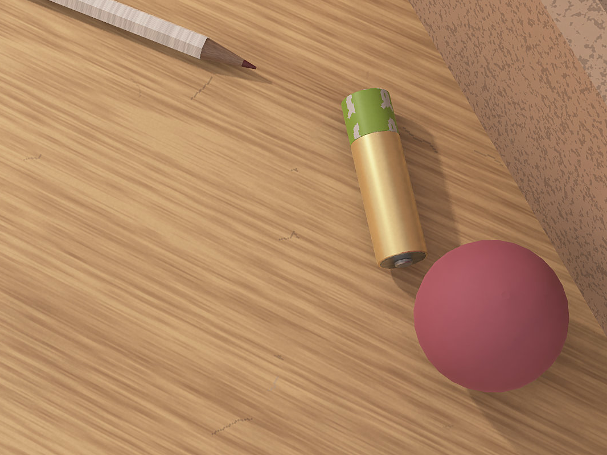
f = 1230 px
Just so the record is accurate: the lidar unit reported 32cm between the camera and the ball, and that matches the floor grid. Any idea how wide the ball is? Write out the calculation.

Distance from the camera = 32.0 cm, as given
Edges: (414, 316), (568, 316)
Size in pixels = 568 - 414 = 154 px
True size = distance from the camera * size in pixels / focal length = 32.0 * 154 / 1230 = 4.0 cm
